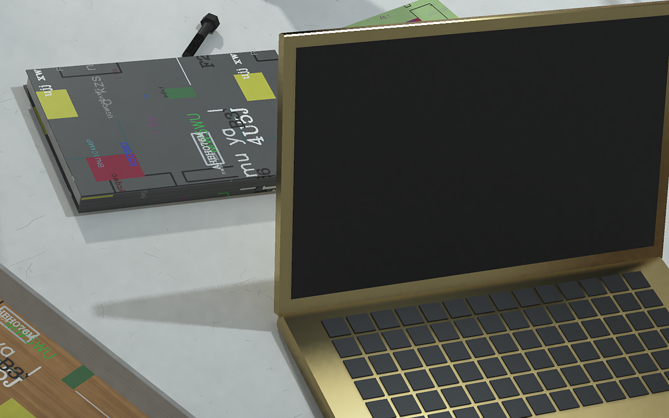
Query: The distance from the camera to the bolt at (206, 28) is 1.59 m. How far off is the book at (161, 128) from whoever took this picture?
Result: 1.48 m
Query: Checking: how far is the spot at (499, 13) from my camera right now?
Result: 1.71 m
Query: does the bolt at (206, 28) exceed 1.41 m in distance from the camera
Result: yes
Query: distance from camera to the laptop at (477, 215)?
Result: 1.42 m
